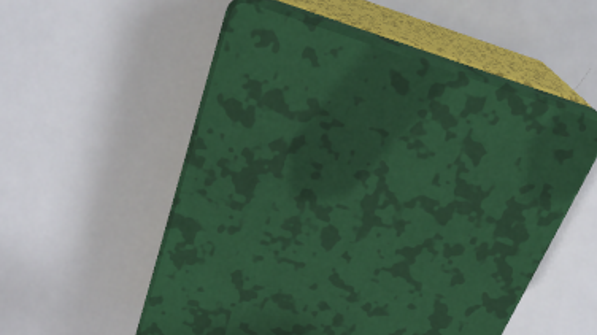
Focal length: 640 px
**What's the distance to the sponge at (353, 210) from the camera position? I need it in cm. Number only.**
12

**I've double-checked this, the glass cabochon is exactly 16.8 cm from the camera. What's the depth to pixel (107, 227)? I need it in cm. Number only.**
17.1

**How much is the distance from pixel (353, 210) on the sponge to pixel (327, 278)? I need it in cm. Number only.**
1.6

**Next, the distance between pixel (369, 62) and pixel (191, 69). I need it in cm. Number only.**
5.8

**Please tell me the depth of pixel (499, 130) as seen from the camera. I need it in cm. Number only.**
11.2

